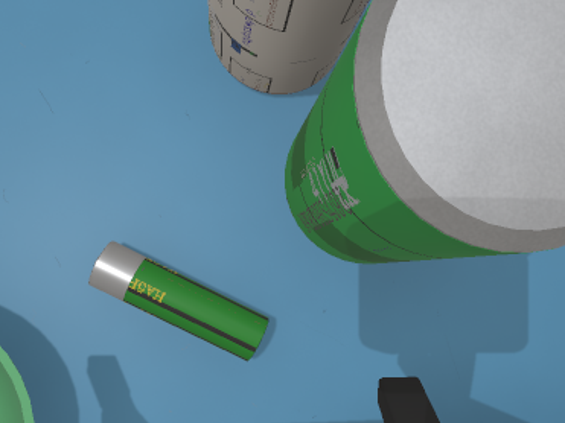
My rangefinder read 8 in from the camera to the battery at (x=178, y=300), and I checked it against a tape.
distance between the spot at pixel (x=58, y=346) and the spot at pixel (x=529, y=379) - 8 in
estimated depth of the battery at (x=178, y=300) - 8 in
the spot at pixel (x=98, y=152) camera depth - 9 in
